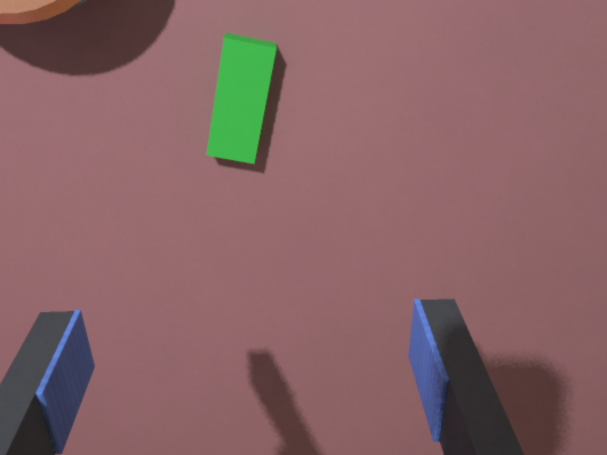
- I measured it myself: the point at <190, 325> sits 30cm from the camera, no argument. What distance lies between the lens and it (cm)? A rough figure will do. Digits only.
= 30
